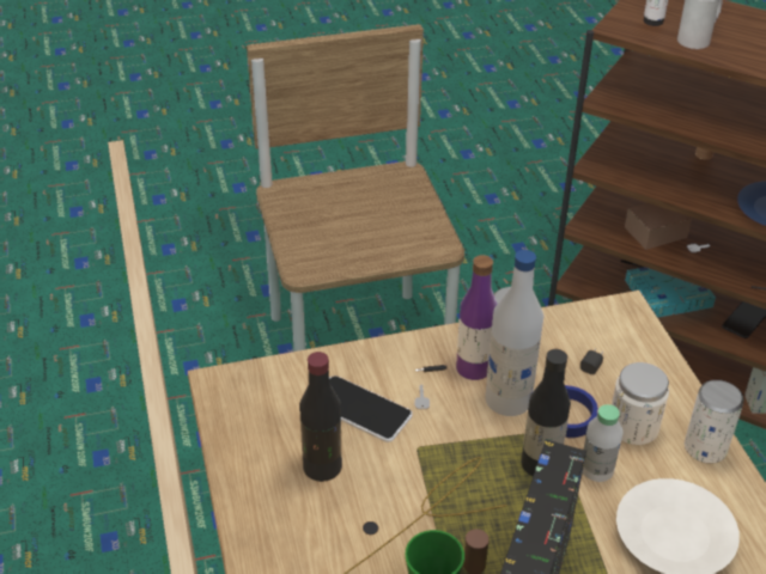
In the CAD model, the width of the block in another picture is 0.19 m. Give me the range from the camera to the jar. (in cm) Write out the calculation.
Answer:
True size ≈ 7.6 cm
Opposite edges: (613, 397), (663, 409)
Size in the image = √((663 − 613)² + (409 − 397)²) = 51 px
Focal length ≈ 1130 px
Distance from the camera = focal length × true size / size in the image = 1130 × 7.6 / 51 = 168.4 cm
